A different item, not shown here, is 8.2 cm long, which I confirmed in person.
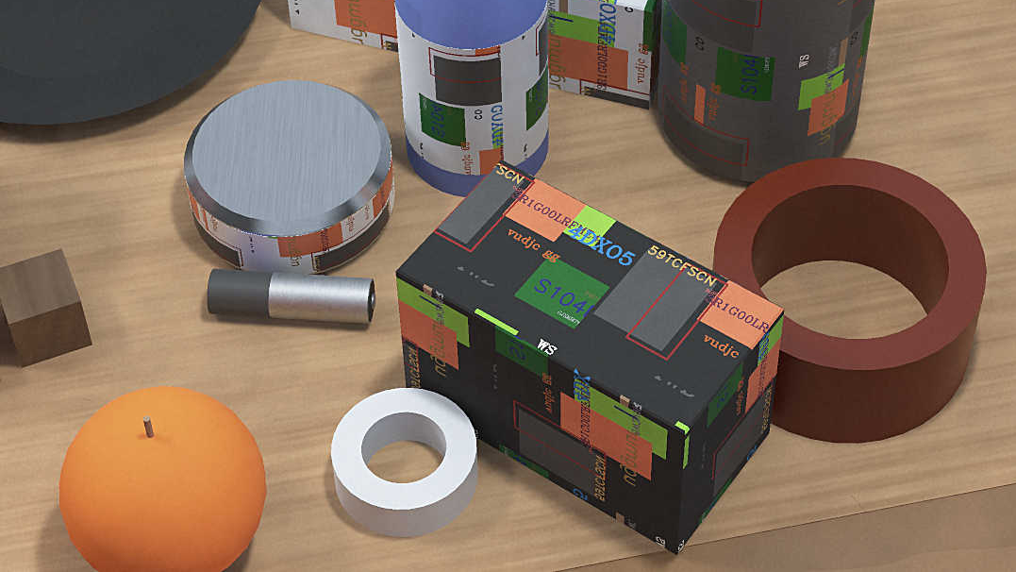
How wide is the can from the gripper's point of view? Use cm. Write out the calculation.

Depth: about 91.1 cm
Opposite edges: (187, 187), (393, 169)
Span in the image = sqrt((393 - 187)^2 + (187 - 169)^2) = 207 px
Focal length: about 2240 px
Real span = depth * span in the image / focal length = 91.1 * 207 / 2240 = 8.4 cm
